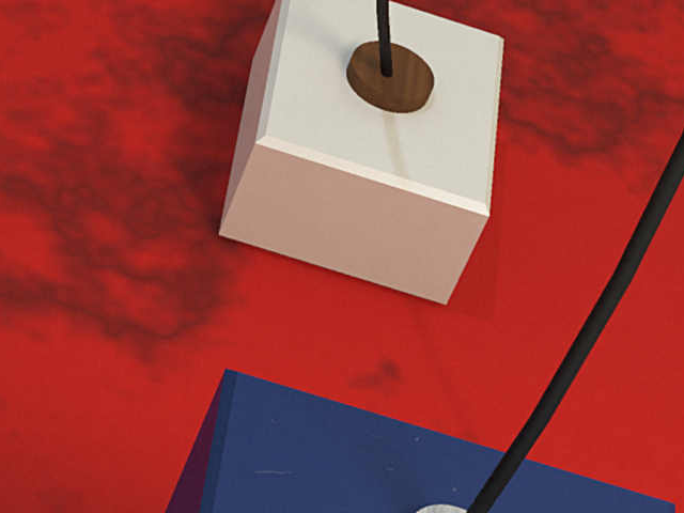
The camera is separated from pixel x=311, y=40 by 29.7 in.
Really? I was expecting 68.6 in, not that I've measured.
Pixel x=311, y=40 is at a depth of 29.7 in.
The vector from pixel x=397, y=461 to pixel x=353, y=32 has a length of 10.8 in.
